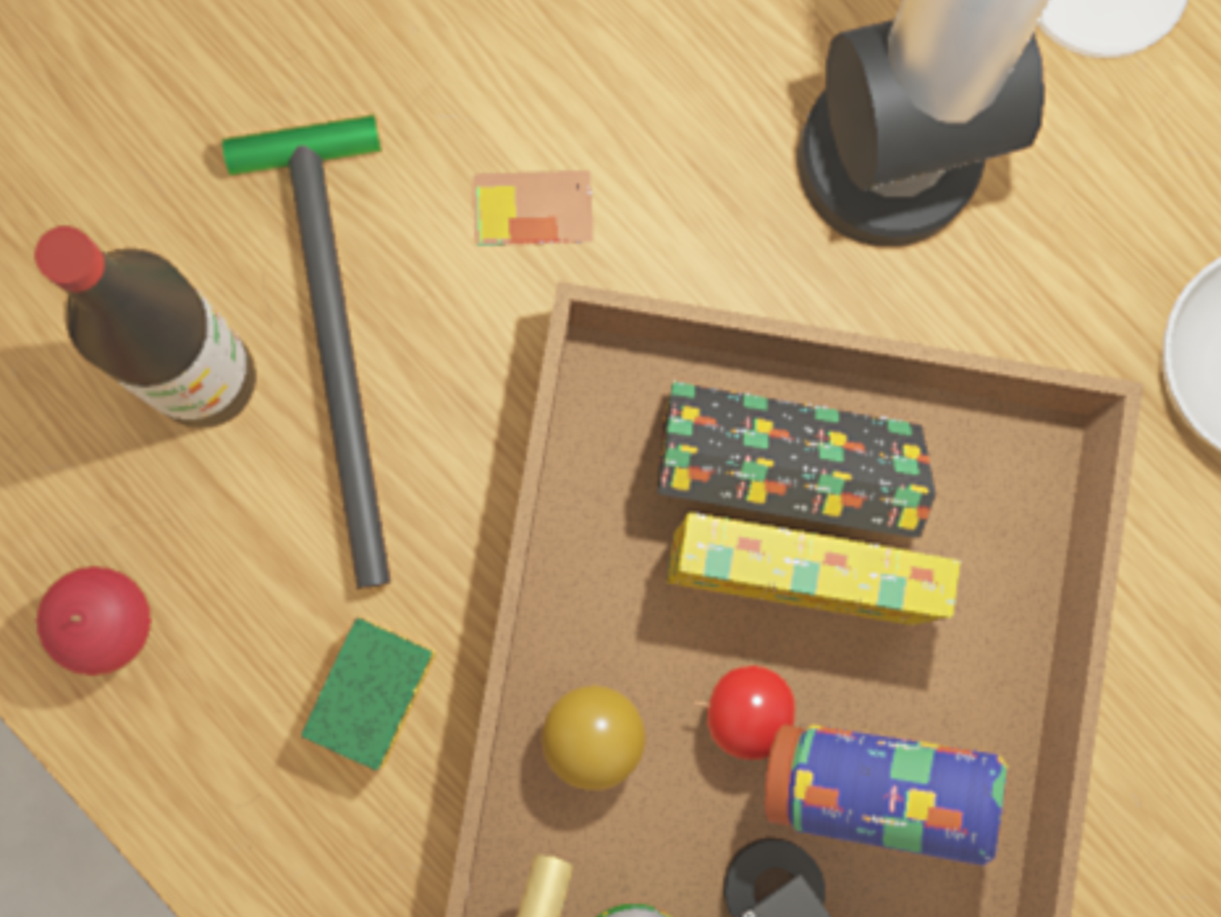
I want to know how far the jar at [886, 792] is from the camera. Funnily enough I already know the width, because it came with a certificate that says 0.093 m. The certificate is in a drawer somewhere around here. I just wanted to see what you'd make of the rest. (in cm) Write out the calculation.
Actual size ≈ 9.3 cm (from the question)
Opposite edges: (876, 845), (893, 739)
Size in pixels = √((893 - 876)² + (845 - 739)²) = 107 px
Focal length ≈ 1430 px
Depth = focal length · actual size / size in pixels = 1430 · 9.3 / 107 = 124.3 cm
